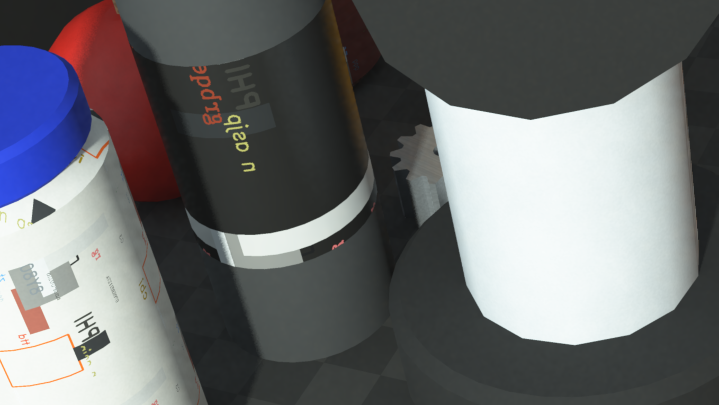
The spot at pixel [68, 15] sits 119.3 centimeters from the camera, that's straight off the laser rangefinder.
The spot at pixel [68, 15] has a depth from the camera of 119.3 centimeters.
